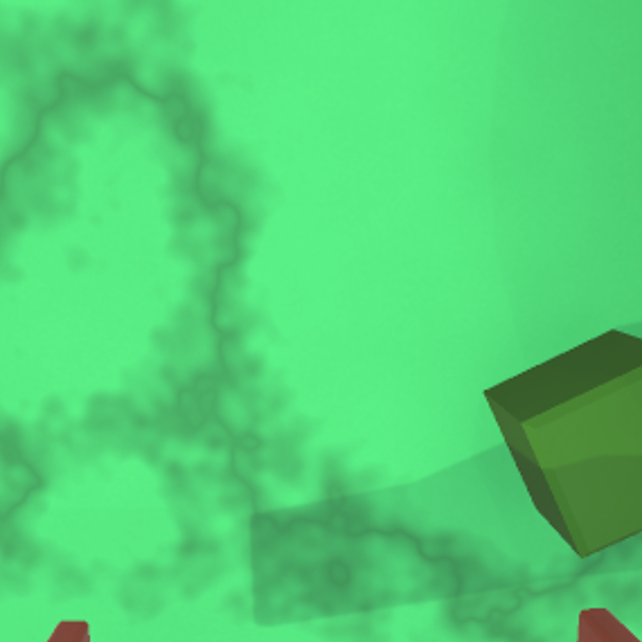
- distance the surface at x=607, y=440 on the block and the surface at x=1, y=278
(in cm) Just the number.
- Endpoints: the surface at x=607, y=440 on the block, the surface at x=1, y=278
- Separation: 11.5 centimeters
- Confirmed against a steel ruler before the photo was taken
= 11.5
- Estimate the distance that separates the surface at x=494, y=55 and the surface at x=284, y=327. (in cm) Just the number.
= 6.3
